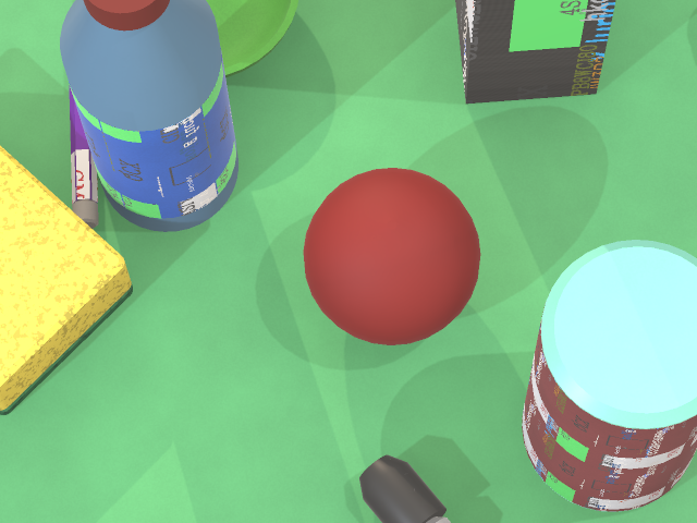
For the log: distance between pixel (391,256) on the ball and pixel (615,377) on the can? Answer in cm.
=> 11.3
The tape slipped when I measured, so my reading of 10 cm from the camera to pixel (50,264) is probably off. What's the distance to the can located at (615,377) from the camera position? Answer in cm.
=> 74.1
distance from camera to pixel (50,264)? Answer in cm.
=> 85.2
